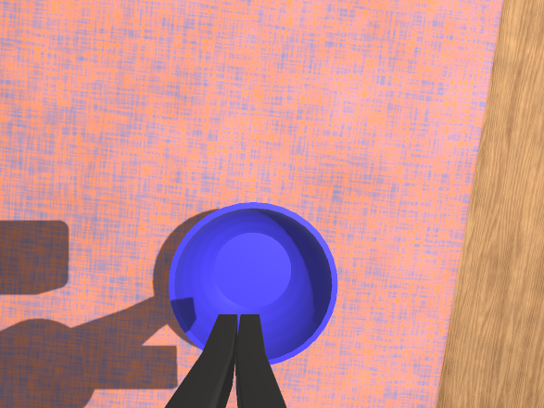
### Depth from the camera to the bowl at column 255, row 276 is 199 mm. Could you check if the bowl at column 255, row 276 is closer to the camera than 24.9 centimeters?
yep

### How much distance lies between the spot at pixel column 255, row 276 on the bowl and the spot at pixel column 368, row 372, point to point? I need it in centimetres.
7.6 centimeters

